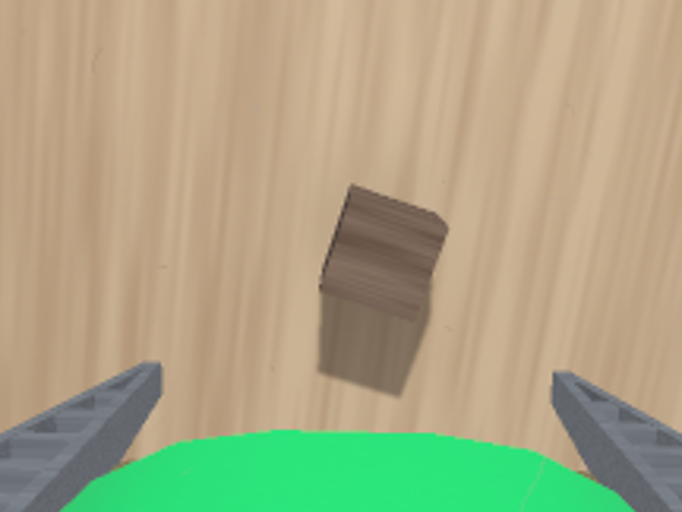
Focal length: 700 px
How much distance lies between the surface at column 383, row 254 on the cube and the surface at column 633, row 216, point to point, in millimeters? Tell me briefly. Close to 63 millimetres.
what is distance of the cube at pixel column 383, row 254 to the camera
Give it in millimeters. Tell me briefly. Somewhere near 142 millimetres.
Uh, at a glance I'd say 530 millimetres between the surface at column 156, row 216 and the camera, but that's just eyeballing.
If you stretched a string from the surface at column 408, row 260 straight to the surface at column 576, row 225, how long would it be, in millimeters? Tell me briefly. ~46 millimetres
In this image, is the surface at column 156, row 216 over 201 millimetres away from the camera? no
